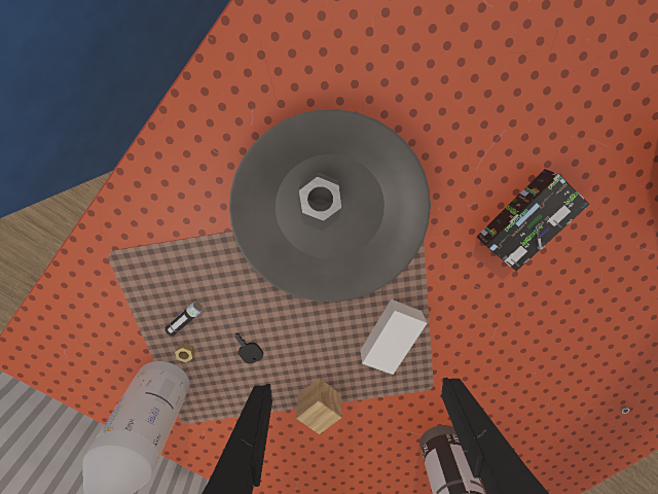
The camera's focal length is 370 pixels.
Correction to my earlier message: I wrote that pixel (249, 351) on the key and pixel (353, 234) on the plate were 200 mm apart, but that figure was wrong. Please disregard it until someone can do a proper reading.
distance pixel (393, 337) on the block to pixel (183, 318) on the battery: 240 mm
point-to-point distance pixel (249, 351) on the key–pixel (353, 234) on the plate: 197 mm
